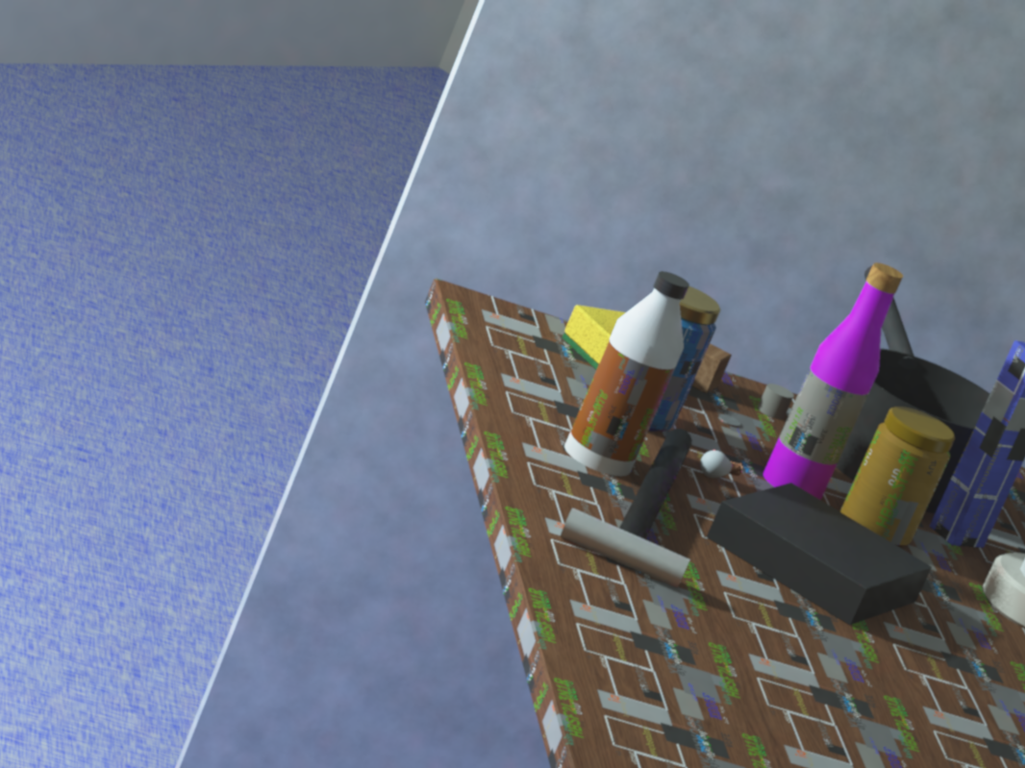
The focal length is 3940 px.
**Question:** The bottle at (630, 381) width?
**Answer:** Roughly 0.06 meters.

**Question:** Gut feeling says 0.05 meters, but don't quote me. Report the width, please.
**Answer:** My estimate is 0.06 meters.

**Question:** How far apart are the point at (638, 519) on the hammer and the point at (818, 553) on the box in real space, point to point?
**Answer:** Roughly 0.17 meters in a straight line.

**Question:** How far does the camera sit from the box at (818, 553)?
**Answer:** Estimated at 3.47 meters.

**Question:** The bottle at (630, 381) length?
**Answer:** 0.19 meters or so.

